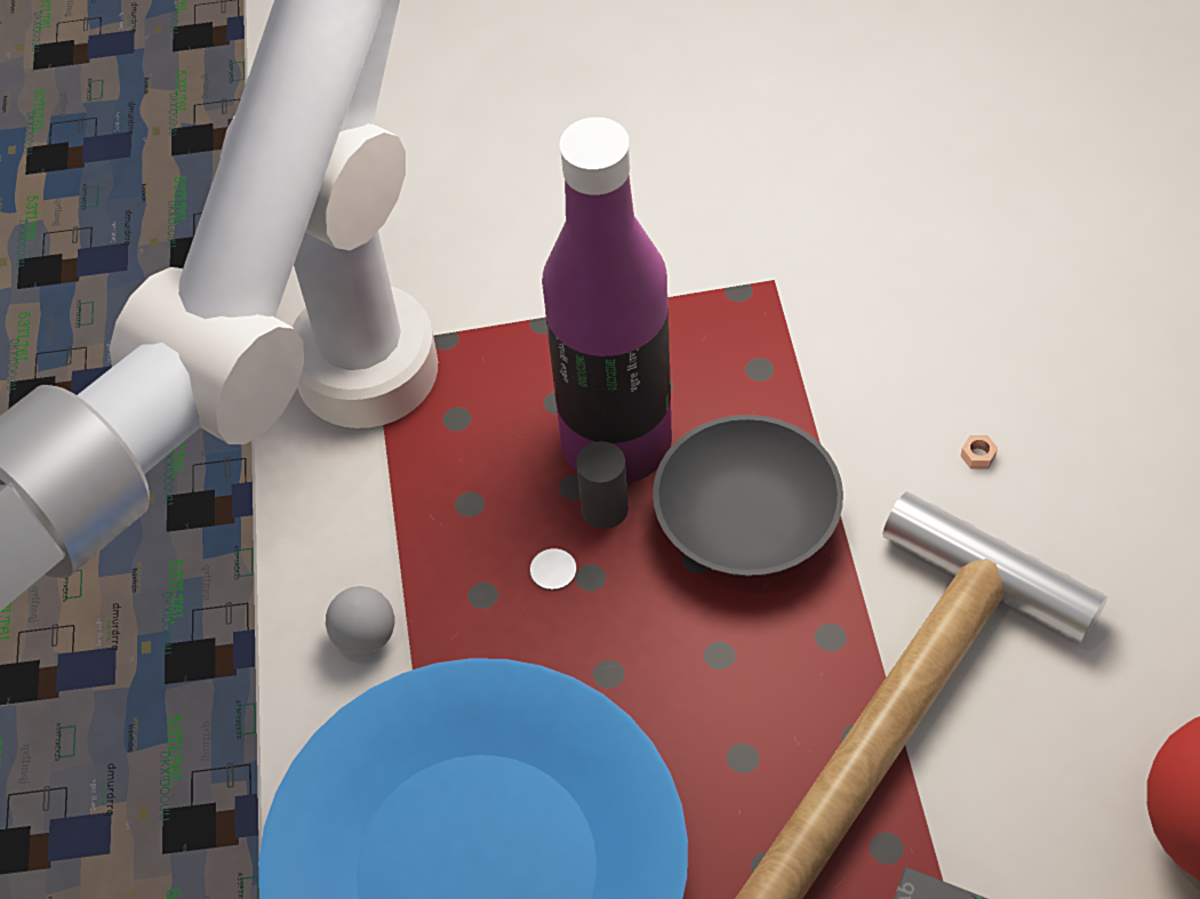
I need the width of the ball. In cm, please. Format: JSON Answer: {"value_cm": 3.3}
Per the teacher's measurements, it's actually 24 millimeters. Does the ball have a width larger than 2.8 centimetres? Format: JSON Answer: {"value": false}
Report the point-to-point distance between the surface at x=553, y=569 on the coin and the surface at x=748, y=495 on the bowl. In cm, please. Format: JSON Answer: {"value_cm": 7.9}
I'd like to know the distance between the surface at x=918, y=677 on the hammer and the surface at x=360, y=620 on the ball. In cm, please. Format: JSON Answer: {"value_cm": 19.5}
